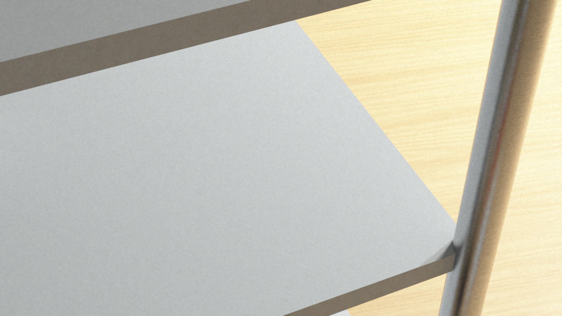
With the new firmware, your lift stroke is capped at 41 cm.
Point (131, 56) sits 26.3 cm from the camera.
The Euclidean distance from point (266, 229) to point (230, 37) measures 12.3 cm.
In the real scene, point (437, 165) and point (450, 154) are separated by 1.8 cm, point to point.
